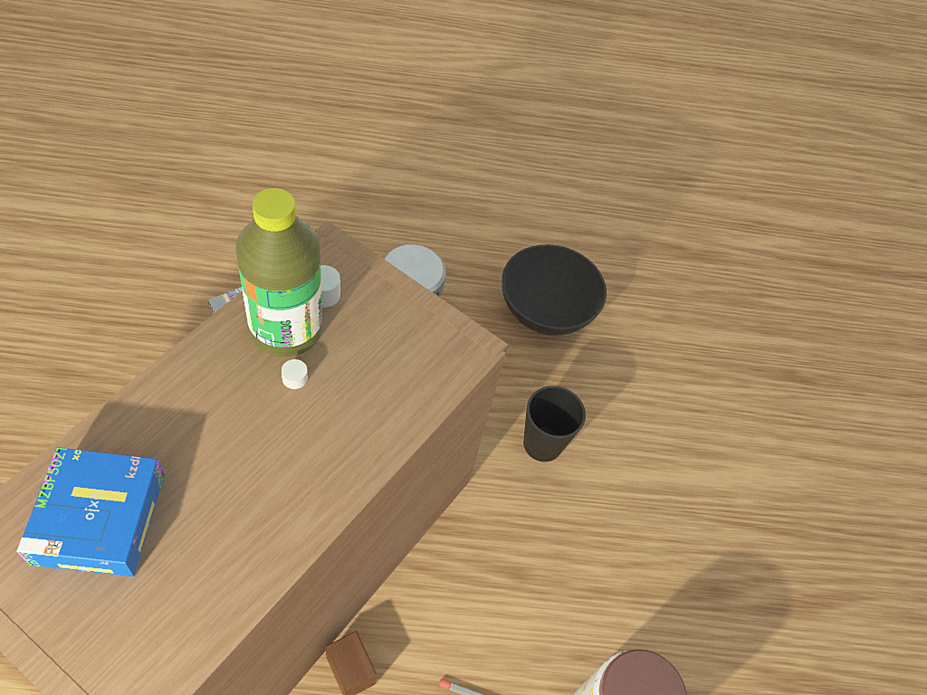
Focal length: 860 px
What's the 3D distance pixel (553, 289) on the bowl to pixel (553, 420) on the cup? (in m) 0.211 m.
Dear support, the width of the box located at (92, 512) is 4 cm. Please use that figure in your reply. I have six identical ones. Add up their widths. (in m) 0.24 m.
